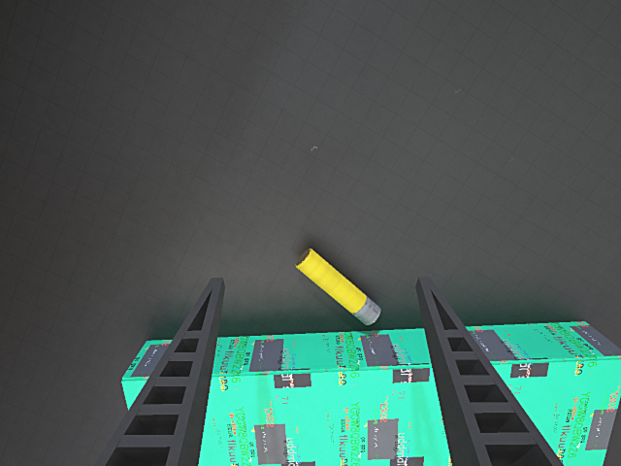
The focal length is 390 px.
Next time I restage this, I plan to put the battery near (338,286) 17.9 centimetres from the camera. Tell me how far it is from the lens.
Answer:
16.9 centimetres
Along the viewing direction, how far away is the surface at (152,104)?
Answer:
15.4 centimetres
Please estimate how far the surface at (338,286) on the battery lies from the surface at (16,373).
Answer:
16.7 centimetres
